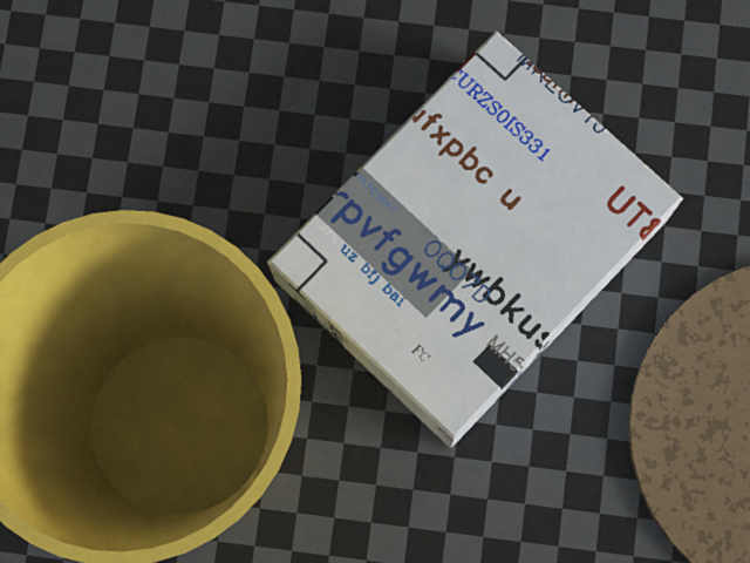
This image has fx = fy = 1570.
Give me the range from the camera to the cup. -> 431 mm
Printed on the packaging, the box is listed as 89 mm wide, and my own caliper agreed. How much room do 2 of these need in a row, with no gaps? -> 178 mm
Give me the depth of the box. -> 410 mm
